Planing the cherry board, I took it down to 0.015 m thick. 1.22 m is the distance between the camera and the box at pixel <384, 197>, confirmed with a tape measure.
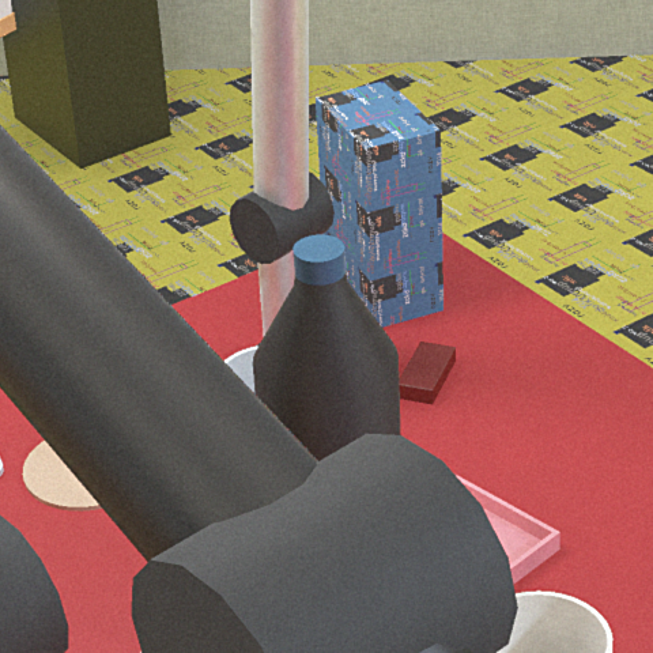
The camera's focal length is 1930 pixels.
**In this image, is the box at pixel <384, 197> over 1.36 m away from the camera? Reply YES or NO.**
NO

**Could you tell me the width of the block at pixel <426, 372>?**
0.03 m wide.

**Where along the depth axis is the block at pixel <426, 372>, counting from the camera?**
1.21 m from the camera.

